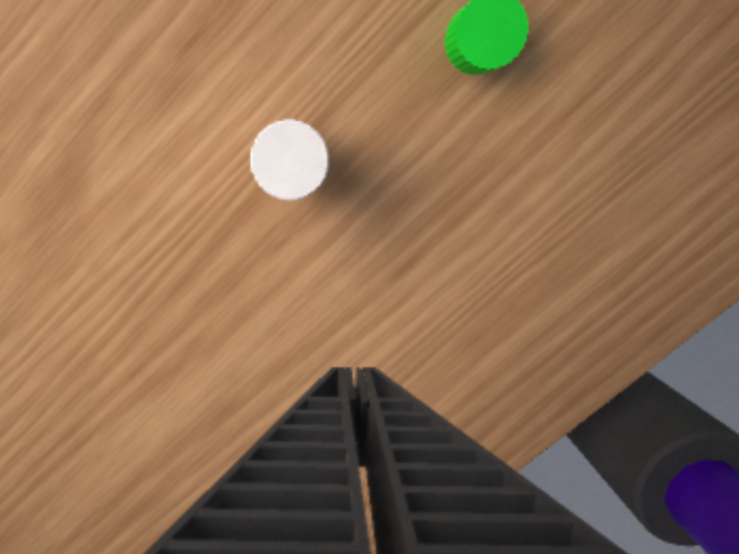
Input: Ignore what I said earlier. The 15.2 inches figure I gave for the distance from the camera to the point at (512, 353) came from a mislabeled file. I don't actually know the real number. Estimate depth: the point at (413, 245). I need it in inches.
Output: 12.7 inches
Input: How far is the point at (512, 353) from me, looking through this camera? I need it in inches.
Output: 13.8 inches
